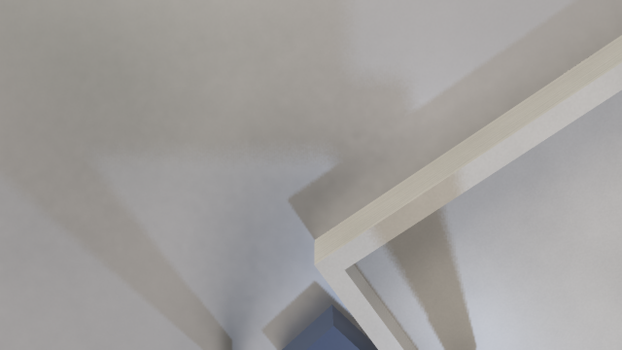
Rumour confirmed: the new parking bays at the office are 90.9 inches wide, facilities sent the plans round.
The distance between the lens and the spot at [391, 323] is 6.1 inches.
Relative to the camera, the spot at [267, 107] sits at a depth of 6 inches.
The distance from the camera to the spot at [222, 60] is 5.9 inches.
